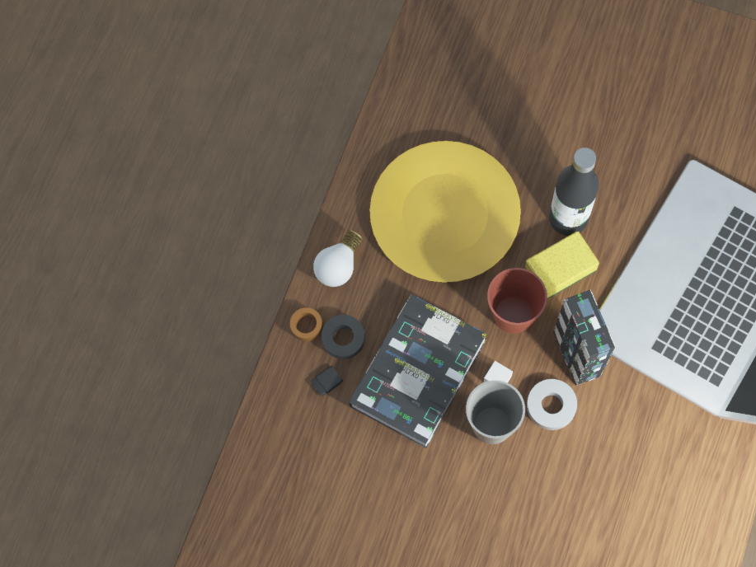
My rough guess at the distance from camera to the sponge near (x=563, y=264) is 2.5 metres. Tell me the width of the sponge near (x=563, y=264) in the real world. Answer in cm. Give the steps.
Depth ≈ 185.4 cm
Edge pixels: (540, 277), (590, 249)
Size in pixels = sqrt((590 - 540)^2 + (277 - 249)^2) = 57 px
Focal length ≈ 1250 px
Actual size = depth * size in pixels / focal length = 185.4 * 57 / 1250 = 8.5 cm
